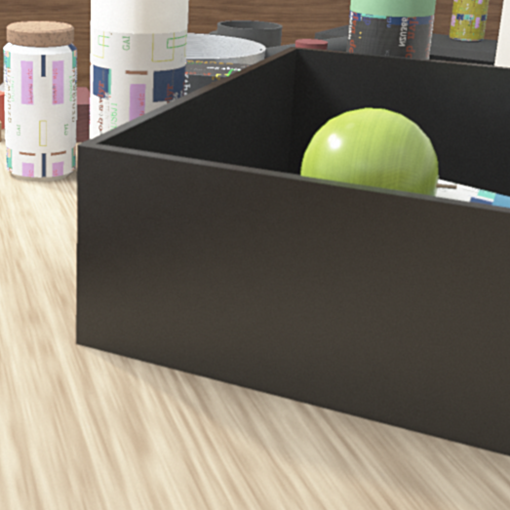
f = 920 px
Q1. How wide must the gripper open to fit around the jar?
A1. Roughly 62 mm.

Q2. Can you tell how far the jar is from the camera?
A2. 806 mm.

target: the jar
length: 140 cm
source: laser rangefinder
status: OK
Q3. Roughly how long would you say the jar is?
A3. 140 cm can't be right. It looks like about 140 mm.

